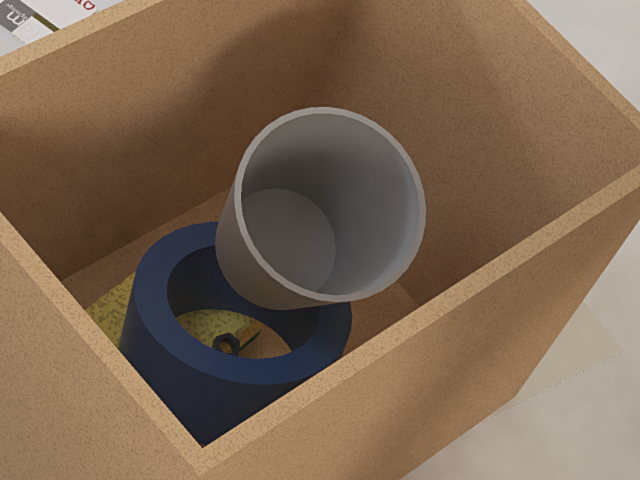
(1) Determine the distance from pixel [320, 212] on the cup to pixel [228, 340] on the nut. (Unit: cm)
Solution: 8 centimetres
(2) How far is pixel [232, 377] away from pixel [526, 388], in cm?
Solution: 23 centimetres
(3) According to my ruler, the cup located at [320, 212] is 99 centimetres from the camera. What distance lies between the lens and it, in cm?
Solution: 99 centimetres
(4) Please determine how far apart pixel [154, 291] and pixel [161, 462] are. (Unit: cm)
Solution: 21 centimetres
